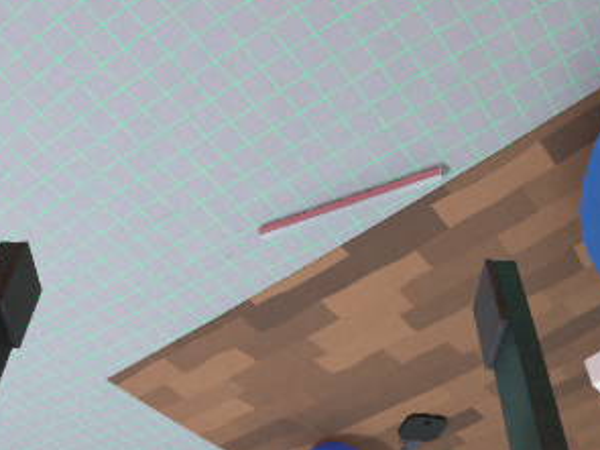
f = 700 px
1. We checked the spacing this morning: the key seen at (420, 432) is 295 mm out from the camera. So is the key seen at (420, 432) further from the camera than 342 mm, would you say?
no
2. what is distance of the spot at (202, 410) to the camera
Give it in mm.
approx. 287 mm
